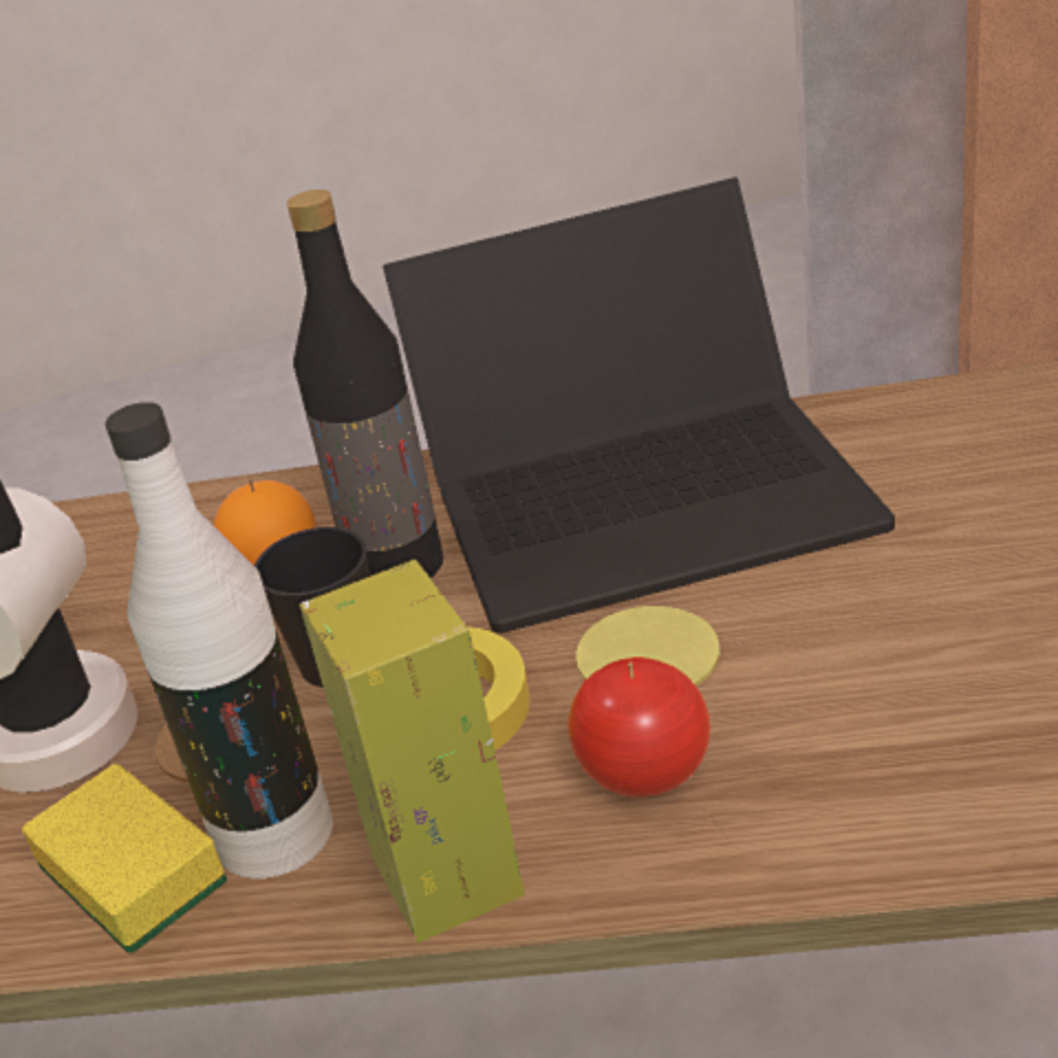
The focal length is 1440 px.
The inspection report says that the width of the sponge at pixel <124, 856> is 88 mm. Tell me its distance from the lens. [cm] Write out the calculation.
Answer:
Actual size = 8.8 cm (your figure)
Endpoints: (76, 902), (171, 807)
Size in pixels = sqrt((171 - 76)^2 + (902 - 807)^2) = 134 px
Distance from the camera = focal length * actual size / size in pixels = 1440 * 8.8 / 134 = 94.6 cm
